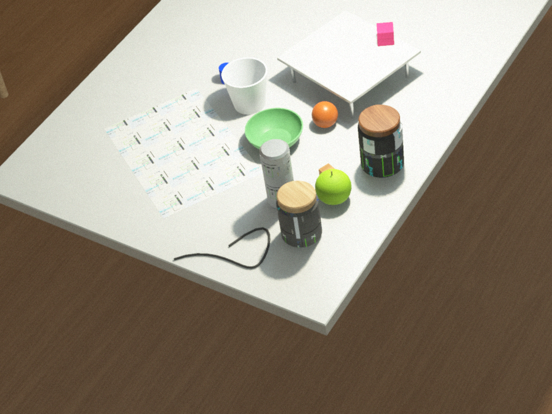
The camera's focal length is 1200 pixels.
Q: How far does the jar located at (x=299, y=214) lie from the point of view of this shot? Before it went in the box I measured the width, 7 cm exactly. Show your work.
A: True span = 7.0 cm (from the question)
Edges: (278, 216), (319, 211)
Apparent span = √((319 - 278)² + (216 - 211)²) = 41 px
Distance = focal length · true span / apparent span = 1200 · 7.0 / 41 = 204.9 cm
